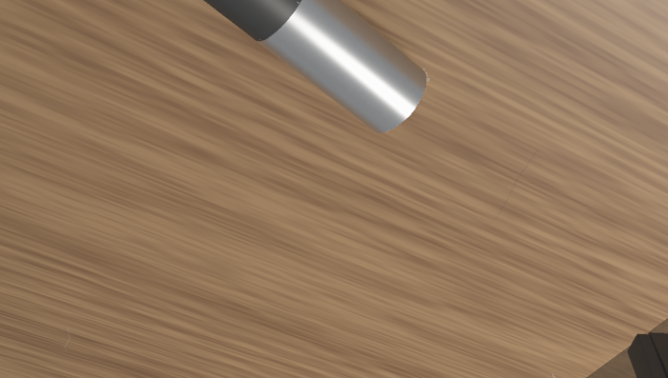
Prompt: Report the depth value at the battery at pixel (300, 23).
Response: approx. 18.8 cm

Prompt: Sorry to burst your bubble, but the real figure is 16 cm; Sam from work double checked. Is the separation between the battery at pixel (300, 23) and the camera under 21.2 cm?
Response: yes

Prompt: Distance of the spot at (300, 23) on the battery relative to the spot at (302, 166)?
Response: approx. 5.5 cm

